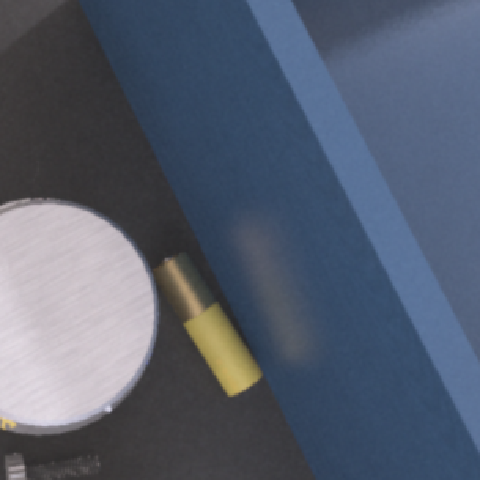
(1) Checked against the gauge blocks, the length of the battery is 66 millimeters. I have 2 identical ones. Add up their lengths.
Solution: 132 millimeters
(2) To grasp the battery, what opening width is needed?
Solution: 17 millimeters
